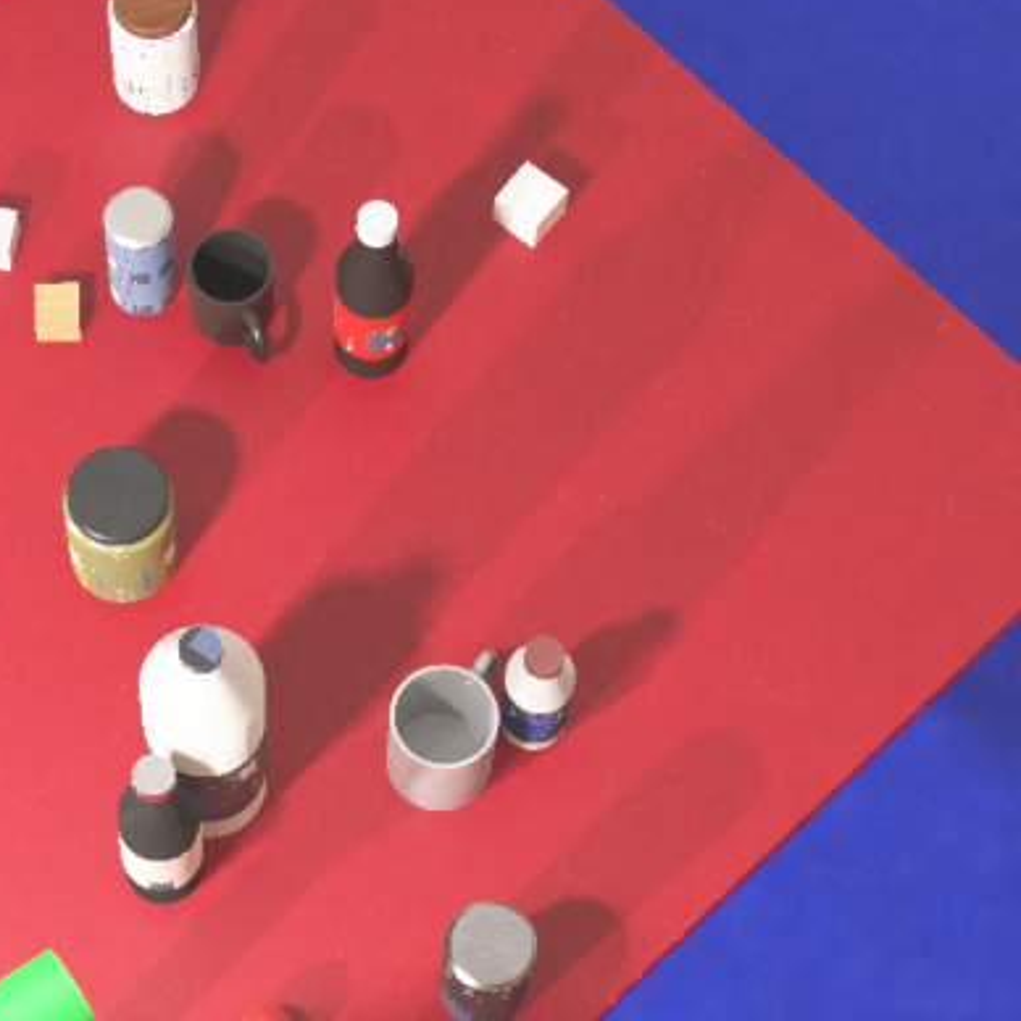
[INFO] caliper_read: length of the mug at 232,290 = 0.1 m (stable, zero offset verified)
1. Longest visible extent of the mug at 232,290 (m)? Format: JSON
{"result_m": 0.1}
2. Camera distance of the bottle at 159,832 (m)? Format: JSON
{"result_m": 2.9}
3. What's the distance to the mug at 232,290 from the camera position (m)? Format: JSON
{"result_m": 3.3}
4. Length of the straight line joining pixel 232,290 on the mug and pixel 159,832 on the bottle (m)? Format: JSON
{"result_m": 0.6}
